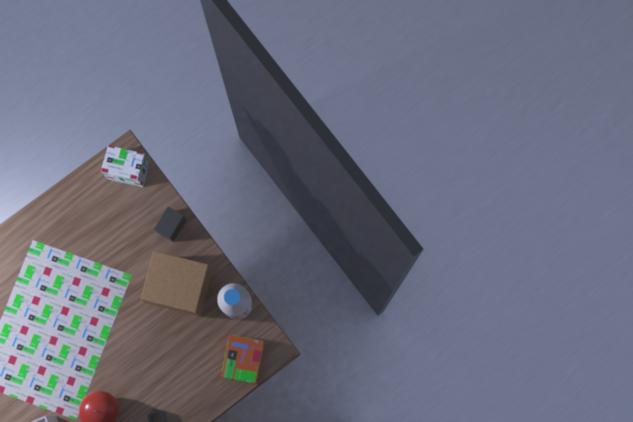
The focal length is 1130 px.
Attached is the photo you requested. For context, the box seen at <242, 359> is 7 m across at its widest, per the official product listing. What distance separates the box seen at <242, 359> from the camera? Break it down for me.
7 m can't be right, so I'll go by the picture.
Real size ~ 6.8 cm
Edges: (225, 355), (259, 362)
Size in the image = sqrt((259 - 225)**2 + (362 - 355)**2) = 35 px
Distance = focal length * real size / size in the image = 1130 * 6.8 / 35 = 219.5 cm
